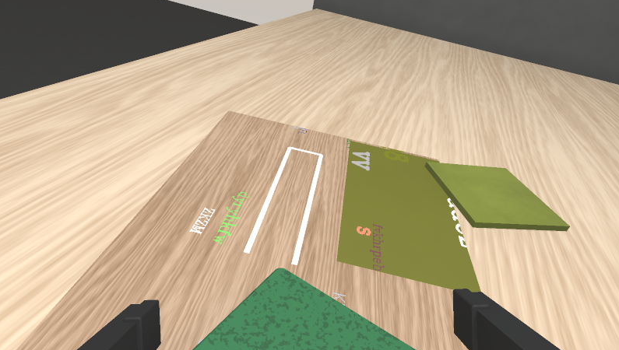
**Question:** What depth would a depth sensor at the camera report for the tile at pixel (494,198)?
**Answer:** 32.1 centimetres

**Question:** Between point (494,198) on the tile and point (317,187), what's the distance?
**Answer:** 15 centimetres

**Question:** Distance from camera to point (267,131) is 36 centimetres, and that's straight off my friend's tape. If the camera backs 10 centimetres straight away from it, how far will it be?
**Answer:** 46 centimetres

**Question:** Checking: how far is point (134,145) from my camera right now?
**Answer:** 29.6 centimetres

